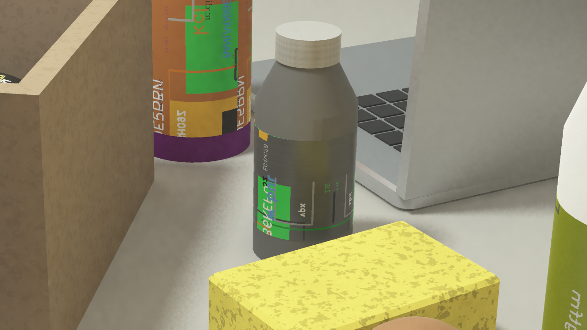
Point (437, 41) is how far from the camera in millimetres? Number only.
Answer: 670
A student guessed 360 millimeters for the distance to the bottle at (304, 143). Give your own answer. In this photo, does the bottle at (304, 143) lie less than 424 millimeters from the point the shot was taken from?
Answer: No.
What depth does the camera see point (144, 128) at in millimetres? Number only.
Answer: 710
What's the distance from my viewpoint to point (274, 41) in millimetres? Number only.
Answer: 972
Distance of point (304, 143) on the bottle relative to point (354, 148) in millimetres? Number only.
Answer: 30
